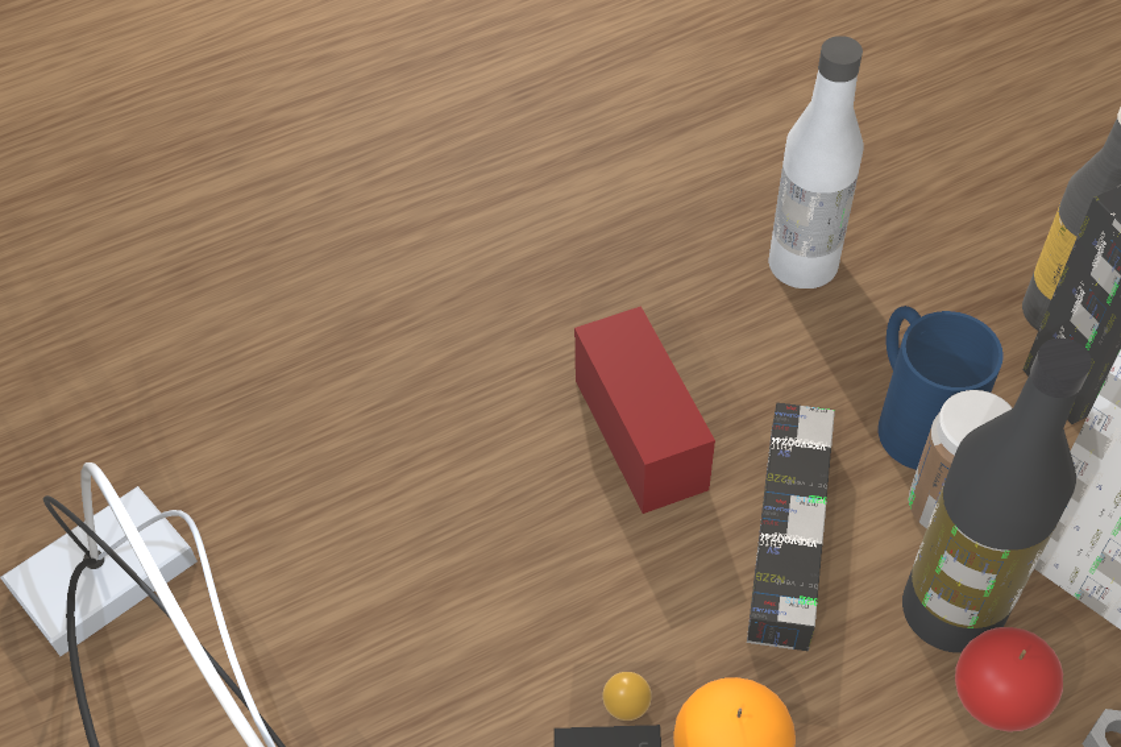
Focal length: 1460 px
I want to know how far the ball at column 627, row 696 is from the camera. 39.8 in
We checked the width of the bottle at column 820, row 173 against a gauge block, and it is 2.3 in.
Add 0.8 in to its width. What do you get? 3.1 in
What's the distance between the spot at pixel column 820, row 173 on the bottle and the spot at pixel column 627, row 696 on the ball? 17.2 in
